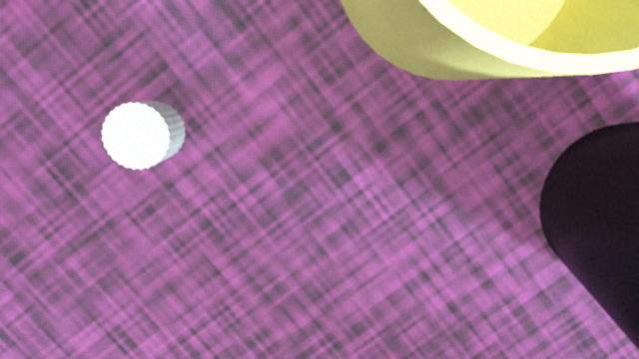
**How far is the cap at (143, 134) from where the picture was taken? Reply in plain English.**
Maybe 142 mm.

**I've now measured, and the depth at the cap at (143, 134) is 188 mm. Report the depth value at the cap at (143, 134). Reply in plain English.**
It's 188 mm away.

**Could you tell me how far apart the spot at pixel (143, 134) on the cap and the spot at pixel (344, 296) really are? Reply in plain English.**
Straight line: 113 mm.

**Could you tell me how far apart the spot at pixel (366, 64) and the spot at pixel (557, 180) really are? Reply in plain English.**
92 mm

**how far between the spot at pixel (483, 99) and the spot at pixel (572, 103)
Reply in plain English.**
Straight line: 38 mm.

